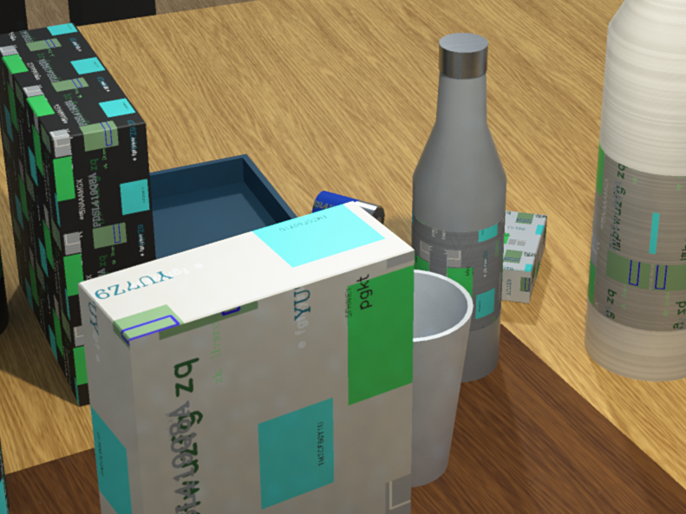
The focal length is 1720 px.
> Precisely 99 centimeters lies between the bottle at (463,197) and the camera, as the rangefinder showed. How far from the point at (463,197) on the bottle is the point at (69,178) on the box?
approx. 22.5 centimeters
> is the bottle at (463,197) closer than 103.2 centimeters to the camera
yep
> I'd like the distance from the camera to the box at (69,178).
approx. 96.5 centimeters
